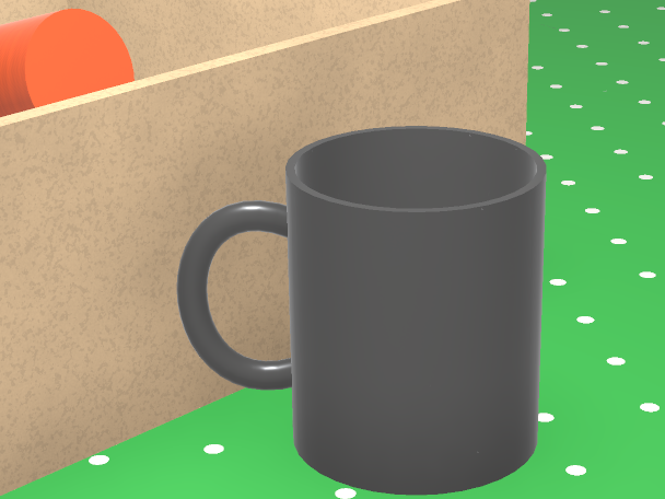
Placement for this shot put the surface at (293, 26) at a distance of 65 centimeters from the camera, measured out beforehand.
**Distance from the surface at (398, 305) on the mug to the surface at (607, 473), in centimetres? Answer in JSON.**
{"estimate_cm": 7.9}

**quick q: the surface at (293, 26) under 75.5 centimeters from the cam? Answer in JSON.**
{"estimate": true}

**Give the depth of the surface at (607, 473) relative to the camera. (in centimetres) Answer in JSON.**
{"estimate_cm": 47.3}

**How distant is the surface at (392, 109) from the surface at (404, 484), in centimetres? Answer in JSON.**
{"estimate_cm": 13}

